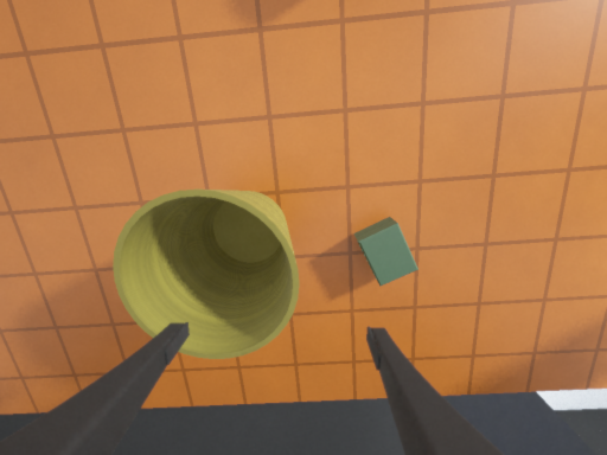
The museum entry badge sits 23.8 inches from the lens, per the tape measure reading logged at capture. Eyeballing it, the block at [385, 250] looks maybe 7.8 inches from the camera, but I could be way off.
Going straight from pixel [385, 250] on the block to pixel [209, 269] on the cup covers 5 inches.
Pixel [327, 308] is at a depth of 9 inches.
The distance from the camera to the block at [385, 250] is 7.5 inches.
